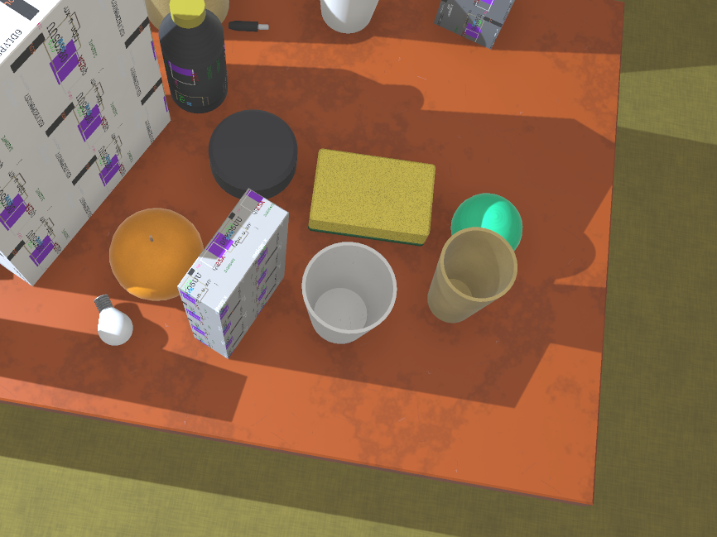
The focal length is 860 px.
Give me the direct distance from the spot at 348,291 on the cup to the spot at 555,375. 209mm
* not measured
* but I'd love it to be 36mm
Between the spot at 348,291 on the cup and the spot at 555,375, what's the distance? 209mm
